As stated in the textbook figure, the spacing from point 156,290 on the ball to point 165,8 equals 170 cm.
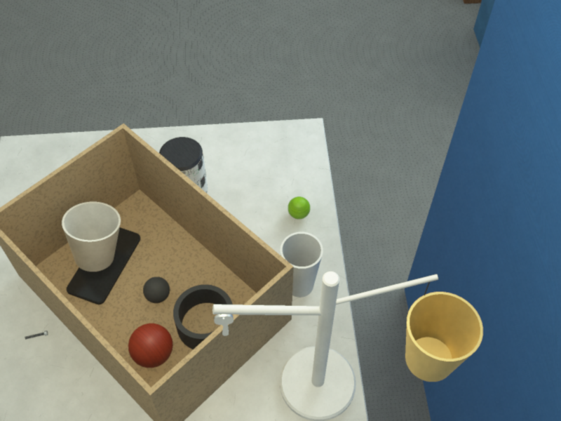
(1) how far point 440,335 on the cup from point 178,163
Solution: Approx. 46.9 cm.
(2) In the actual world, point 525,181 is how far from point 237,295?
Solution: Approx. 45 cm.
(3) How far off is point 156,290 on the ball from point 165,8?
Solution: 170 cm.
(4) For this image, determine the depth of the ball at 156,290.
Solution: Approx. 101.2 cm.
